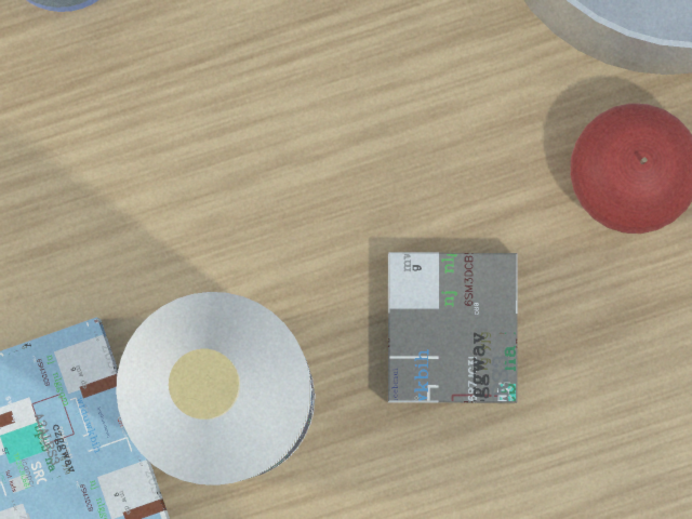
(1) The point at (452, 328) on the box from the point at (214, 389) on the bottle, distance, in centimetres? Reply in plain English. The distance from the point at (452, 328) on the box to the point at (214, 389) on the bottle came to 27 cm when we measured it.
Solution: It's 27 cm, as stated.
